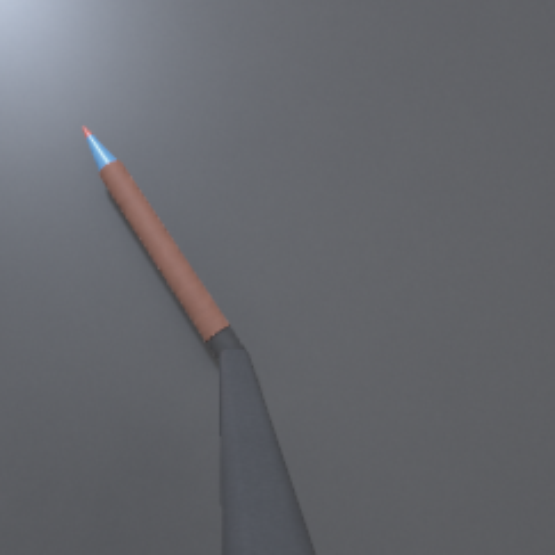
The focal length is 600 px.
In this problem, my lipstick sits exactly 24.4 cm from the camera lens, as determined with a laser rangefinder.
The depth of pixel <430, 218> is 26.2 cm.
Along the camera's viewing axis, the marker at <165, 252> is 23 cm out.
